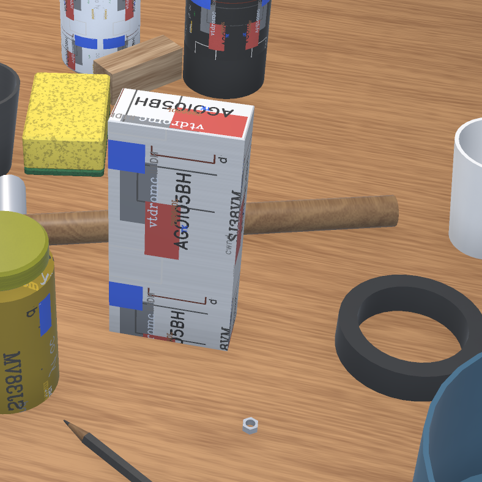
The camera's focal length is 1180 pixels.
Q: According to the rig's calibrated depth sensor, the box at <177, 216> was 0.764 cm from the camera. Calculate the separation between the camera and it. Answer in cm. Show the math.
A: 0.764 cm can't be right, so I'll go by the picture.
True size ≈ 8.9 cm
Edge pixels: (108, 213), (243, 225)
Apparent size = sqrt((243 - 108)^2 + (225 - 213)^2) = 136 px
Depth = focal length * true size / apparent size = 1180 * 8.9 / 136 = 77.2 cm
